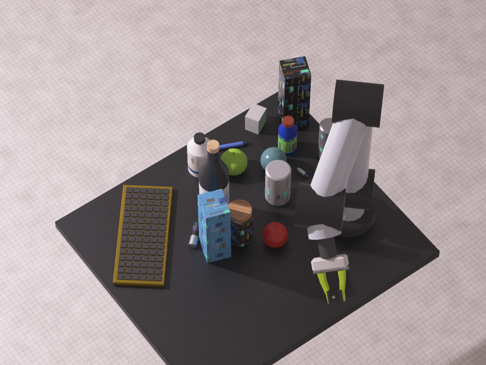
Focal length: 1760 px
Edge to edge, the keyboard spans 13 centimetres.
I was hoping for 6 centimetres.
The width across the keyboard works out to 13 centimetres.
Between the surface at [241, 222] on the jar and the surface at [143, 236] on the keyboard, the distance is 27 centimetres.
